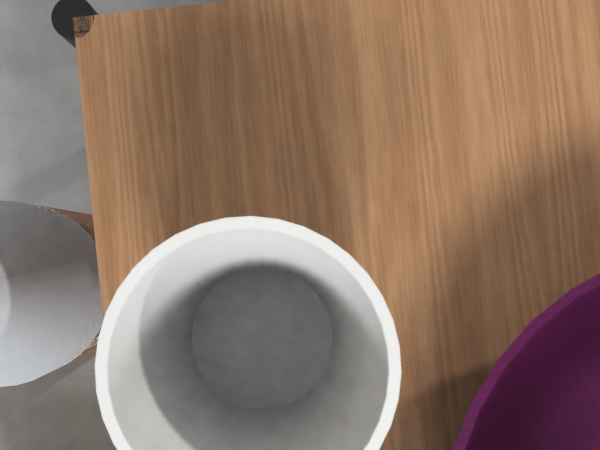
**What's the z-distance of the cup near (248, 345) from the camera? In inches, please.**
13.1

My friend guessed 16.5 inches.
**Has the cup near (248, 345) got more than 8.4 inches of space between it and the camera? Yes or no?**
Yes.

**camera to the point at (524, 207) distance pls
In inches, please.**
13.3

